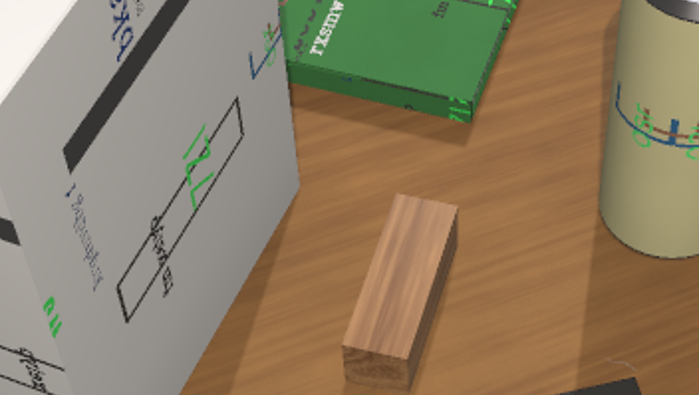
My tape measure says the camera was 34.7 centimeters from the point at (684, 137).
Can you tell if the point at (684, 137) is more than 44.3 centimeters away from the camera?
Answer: no
